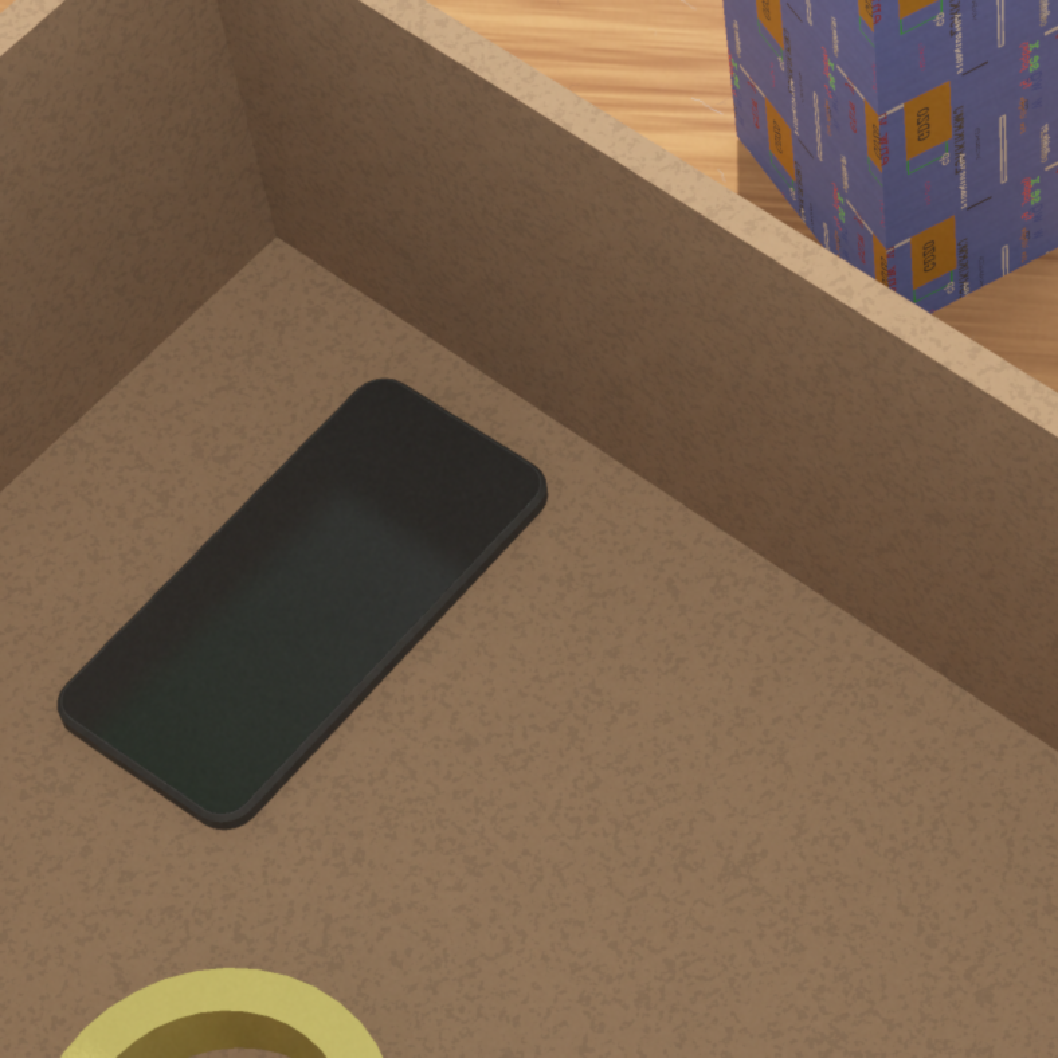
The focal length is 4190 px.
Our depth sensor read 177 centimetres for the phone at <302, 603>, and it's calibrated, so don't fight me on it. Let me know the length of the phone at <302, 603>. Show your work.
Depth = 177.0 cm (from the question)
Edges: (135, 777), (467, 423)
Apparent size = √((467 − 135)² + (777 − 423)²) = 485 px
True size = depth × apparent size ÷ focal length = 177.0 × 485 ÷ 4190 = 20.5 cm
